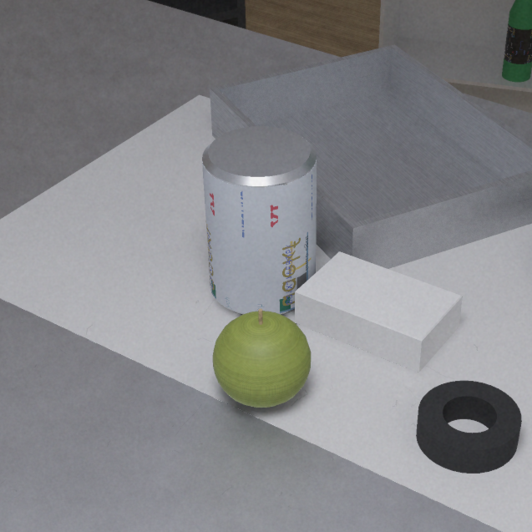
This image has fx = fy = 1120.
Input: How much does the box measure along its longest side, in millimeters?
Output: 102 millimetres.
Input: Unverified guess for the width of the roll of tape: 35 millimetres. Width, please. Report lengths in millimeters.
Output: 59 millimetres.
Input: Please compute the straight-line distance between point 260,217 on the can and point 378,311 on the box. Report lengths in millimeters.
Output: 98 millimetres.
